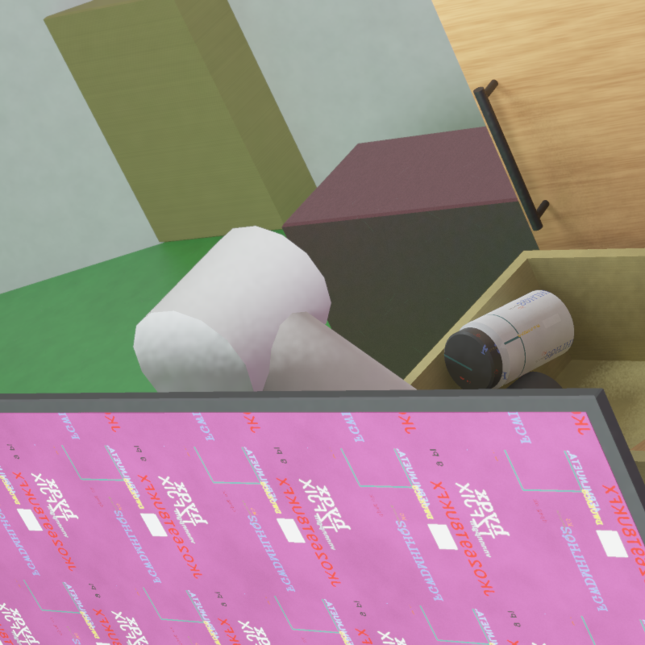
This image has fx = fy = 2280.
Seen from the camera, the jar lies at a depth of 200 centimeters.
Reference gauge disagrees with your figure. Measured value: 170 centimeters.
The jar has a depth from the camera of 170 centimeters.
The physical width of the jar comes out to 5 centimeters.
